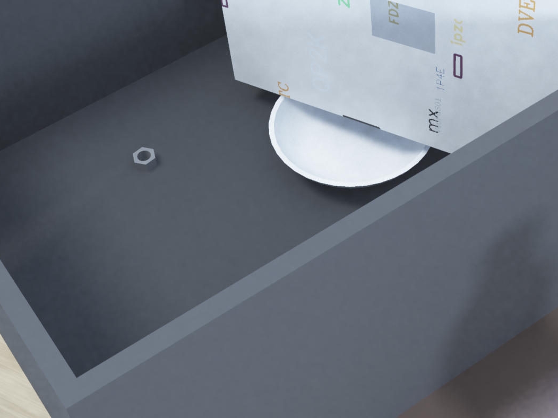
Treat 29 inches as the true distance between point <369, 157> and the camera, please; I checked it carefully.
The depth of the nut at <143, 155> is 30 inches.
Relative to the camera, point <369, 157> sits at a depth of 29 inches.
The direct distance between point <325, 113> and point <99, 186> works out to 7 inches.
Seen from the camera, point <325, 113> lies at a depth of 30 inches.
